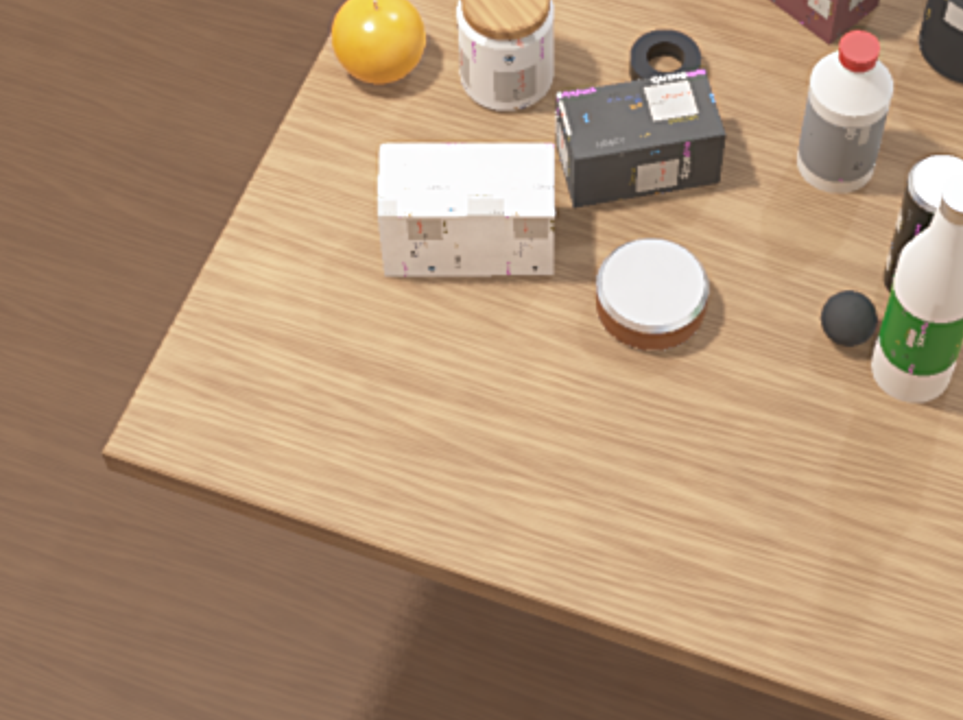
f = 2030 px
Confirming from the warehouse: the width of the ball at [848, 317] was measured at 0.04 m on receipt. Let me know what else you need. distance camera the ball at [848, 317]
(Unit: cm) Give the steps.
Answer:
True size ≈ 4.0 cm (as stated)
Edges: (822, 318), (876, 318)
Size in the image = 876 − 822 = 54 px
Depth = focal length × true size / size in the image = 2030 × 4.0 / 54 = 150.4 cm
